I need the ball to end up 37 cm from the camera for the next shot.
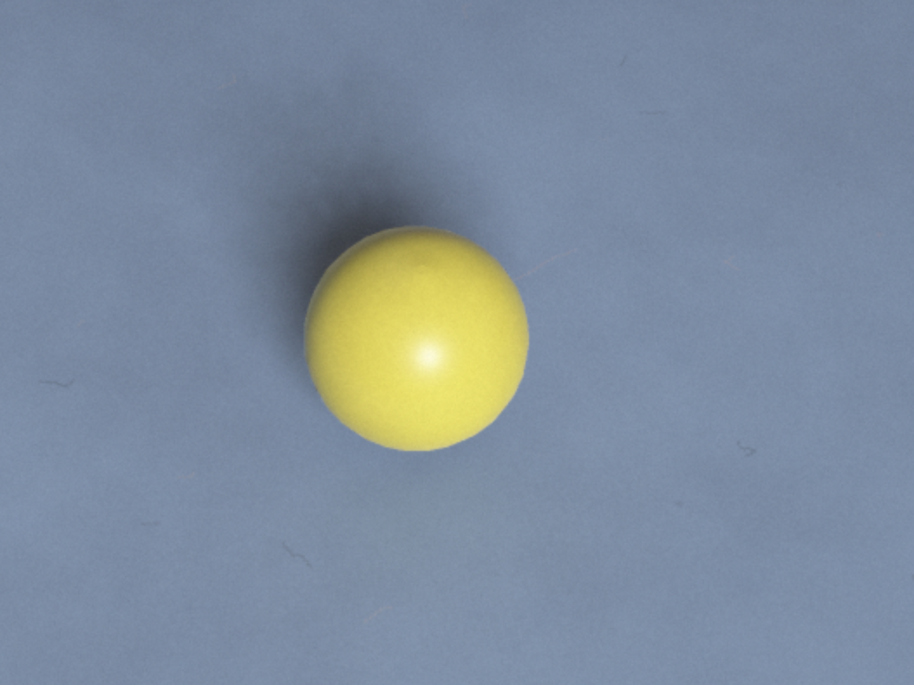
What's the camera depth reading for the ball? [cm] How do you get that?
Actual size ≈ 3.8 cm
Opposite edges: (306, 339), (528, 339)
Size in the image = 528 − 306 = 222 px
Focal length ≈ 1850 px
Depth = focal length × actual size ÷ size in the image = 1850 × 3.8 ÷ 222 = 31.7 cm
